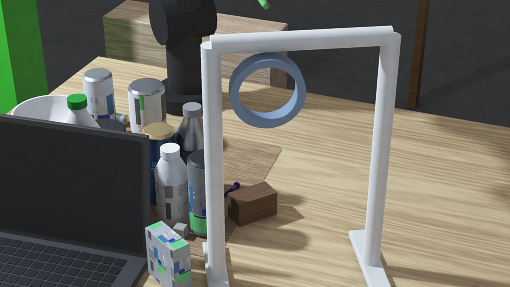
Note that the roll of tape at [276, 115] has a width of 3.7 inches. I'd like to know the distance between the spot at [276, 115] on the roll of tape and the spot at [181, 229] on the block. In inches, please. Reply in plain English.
I get 12.1 inches.

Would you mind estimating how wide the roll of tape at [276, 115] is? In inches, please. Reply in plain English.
3.7 inches wide.

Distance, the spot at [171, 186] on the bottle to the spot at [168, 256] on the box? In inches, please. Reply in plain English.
I get 6.2 inches.

